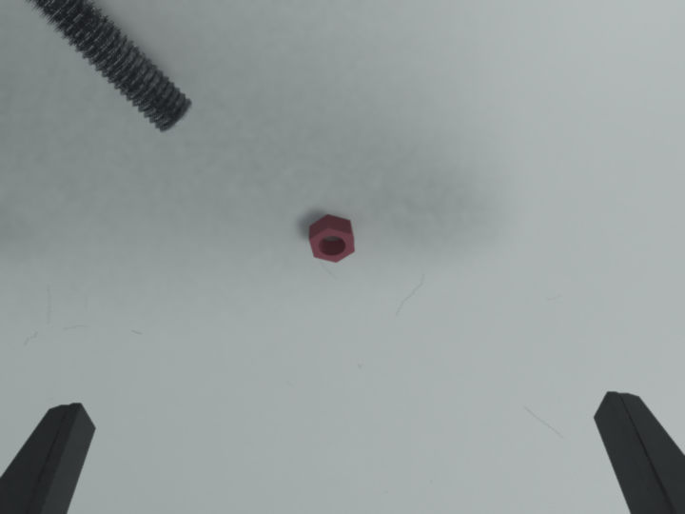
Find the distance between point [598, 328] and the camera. 6.3 inches.
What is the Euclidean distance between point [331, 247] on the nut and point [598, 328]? 3.3 inches.
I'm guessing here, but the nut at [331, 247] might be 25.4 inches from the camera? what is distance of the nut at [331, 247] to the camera 5.2 inches.
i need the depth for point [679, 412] 7.6 inches.
